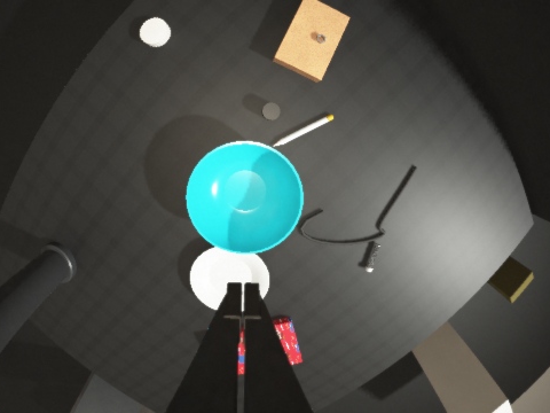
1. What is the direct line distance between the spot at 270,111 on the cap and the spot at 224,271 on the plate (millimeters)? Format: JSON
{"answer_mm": 283}
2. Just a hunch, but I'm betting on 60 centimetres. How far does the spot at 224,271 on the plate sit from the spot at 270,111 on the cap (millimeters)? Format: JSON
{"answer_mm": 283}
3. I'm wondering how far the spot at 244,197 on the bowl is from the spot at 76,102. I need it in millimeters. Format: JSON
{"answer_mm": 343}
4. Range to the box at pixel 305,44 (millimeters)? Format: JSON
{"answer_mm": 373}
